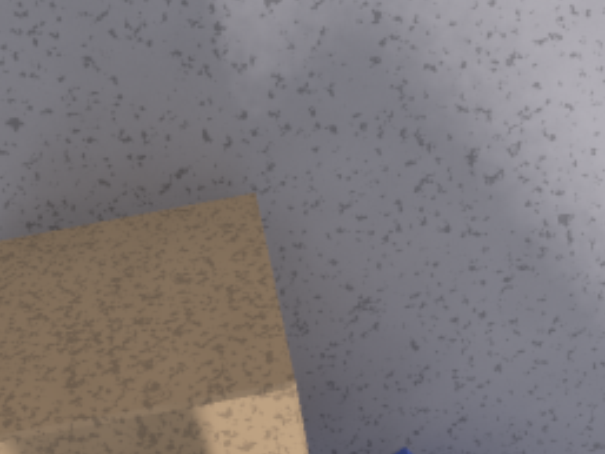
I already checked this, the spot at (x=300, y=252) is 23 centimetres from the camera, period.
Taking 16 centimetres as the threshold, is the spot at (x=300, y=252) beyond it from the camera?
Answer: Yep.
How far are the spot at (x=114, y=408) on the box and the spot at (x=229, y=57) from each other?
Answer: I get 9 centimetres.
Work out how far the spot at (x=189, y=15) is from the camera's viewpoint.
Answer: The depth is 20 centimetres.
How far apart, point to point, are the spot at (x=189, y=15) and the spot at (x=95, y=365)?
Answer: 9 centimetres
